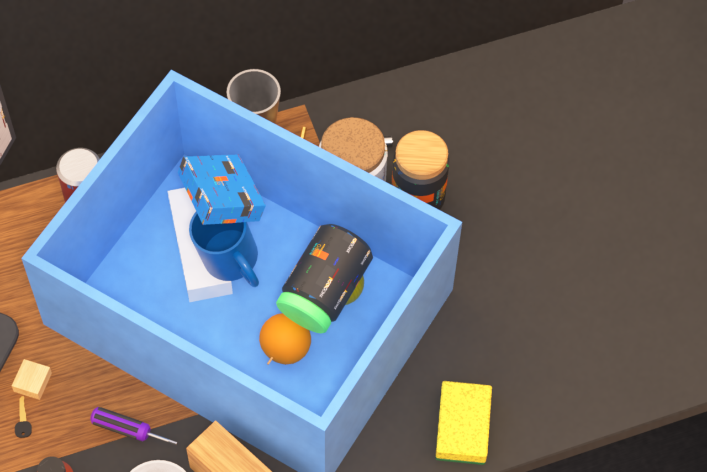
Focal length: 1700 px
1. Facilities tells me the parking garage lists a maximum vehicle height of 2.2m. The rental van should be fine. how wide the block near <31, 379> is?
~0.04m
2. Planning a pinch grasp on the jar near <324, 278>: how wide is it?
~0.07m
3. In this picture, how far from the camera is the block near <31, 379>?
~2.01m
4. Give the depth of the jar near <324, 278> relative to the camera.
~1.95m
